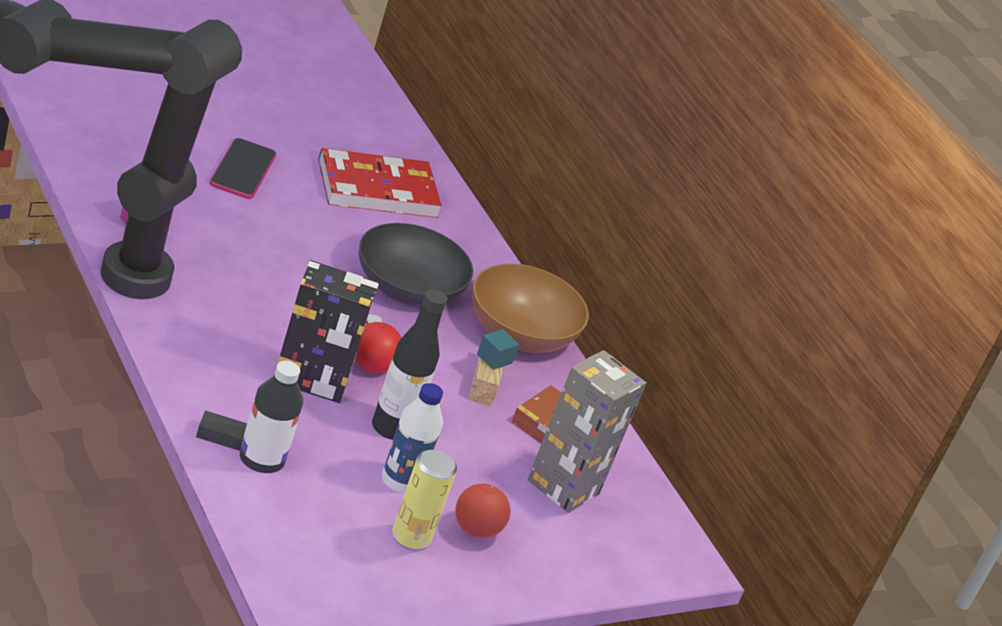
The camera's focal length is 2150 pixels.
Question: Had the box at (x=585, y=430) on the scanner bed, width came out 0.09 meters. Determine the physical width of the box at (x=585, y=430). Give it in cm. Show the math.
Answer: Actual size = 9.0 cm (your figure)
There's nothing to calculate: the width is 9.0 cm.
